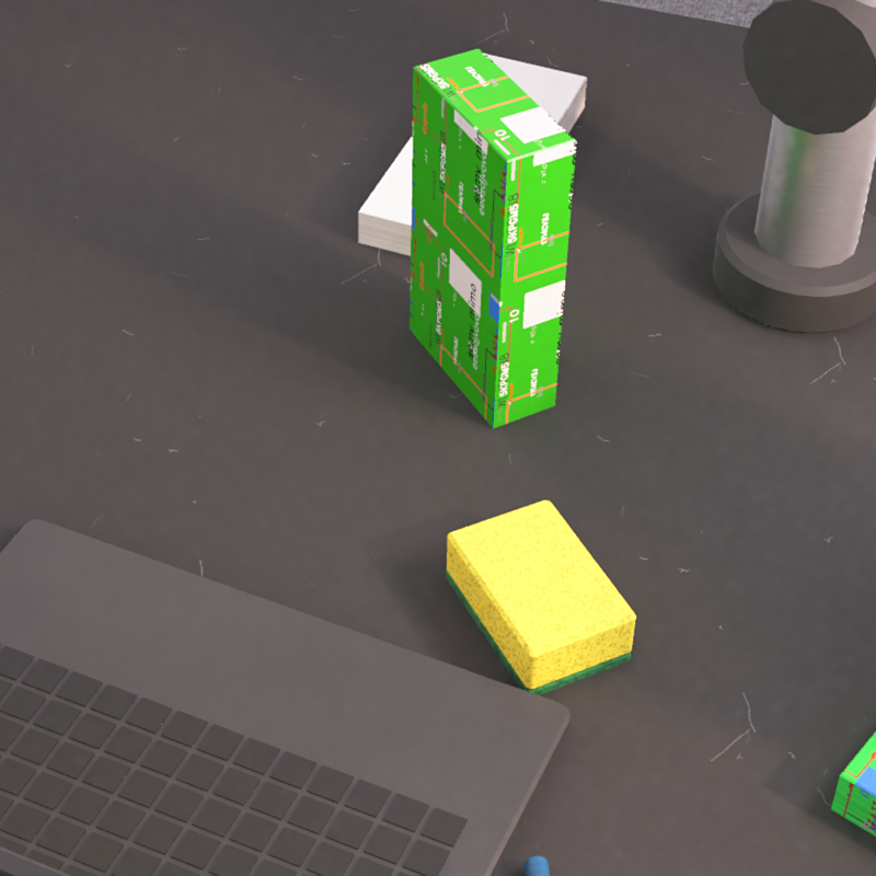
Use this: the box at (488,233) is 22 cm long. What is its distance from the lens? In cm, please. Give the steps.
Real span = 22.0 cm (as stated)
Edges: (490, 424), (494, 64)
Span in pixels = √((494 - 490)² + (424 - 64)²) = 360 px
Focal length ≈ 1990 px
Distance from the camera = focal length · real span / span in pixels = 1990 · 22.0 / 360 = 121.6 cm
